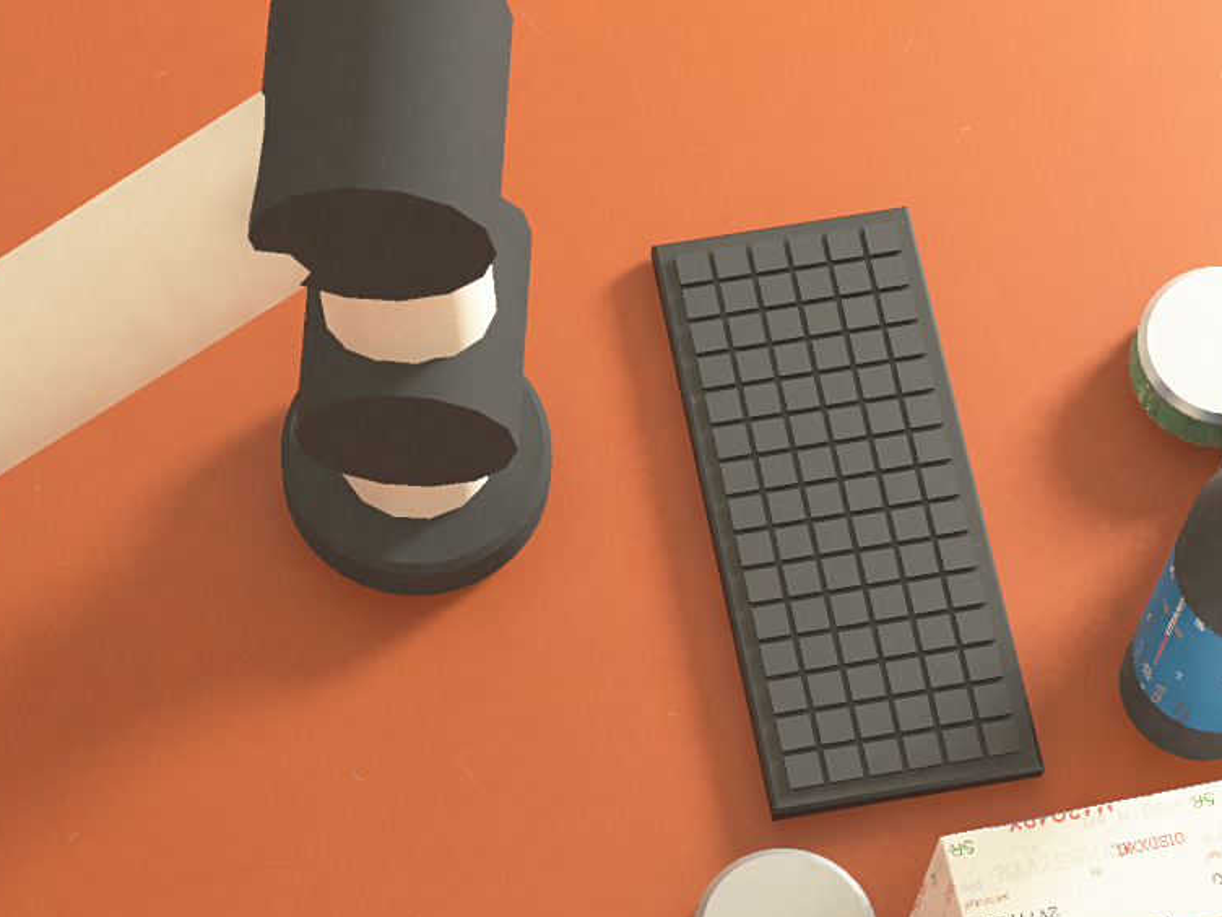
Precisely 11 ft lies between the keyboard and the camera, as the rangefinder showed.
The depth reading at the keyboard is 11 ft.
